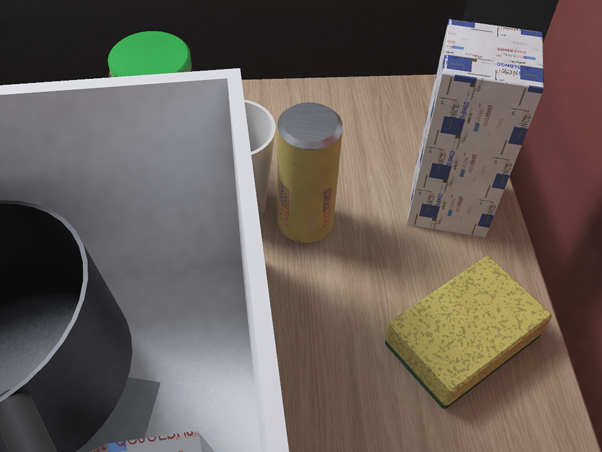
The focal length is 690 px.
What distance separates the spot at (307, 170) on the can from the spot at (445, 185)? My estimate is 13.1 cm.
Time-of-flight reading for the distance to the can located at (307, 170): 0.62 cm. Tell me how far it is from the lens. 0.62 cm can't be right. It looks like about 56.2 cm.
